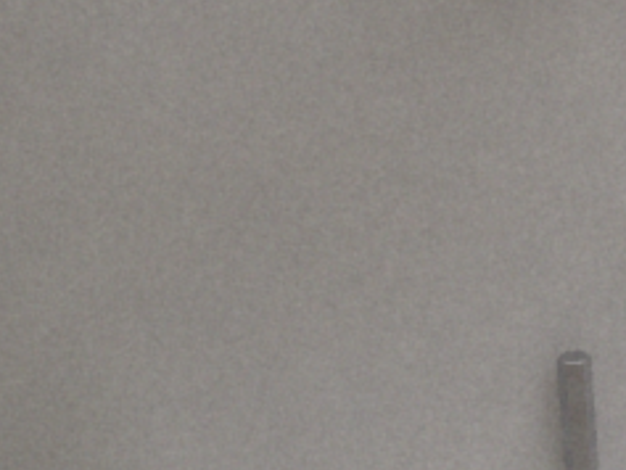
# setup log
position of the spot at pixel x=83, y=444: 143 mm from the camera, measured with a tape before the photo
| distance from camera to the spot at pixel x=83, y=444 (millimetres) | 143 |
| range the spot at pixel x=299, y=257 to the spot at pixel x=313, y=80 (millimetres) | 22 |
